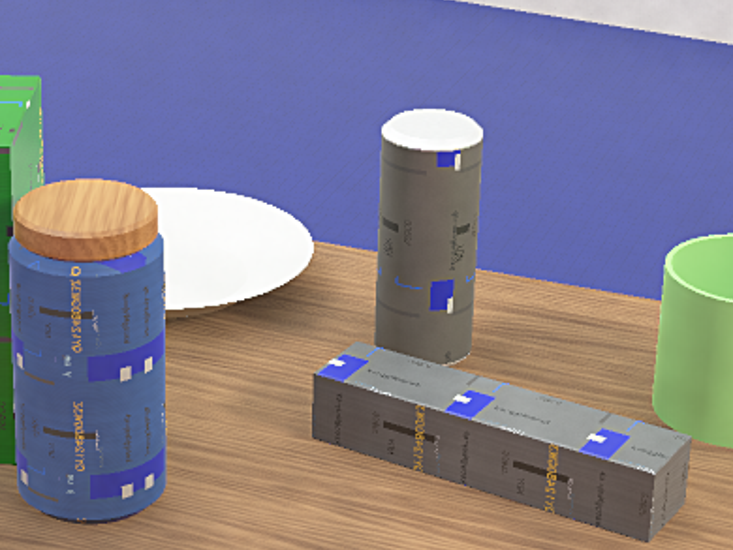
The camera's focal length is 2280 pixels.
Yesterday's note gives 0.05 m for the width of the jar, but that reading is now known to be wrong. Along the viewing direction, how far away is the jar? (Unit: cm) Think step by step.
Actual size ~ 7.1 cm
Endpoints: (12, 351), (164, 351)
Size in the image = 164 - 12 = 152 px
Distance from the camera = focal length * actual size / size in the image = 2280 * 7.1 / 152 = 106.5 cm
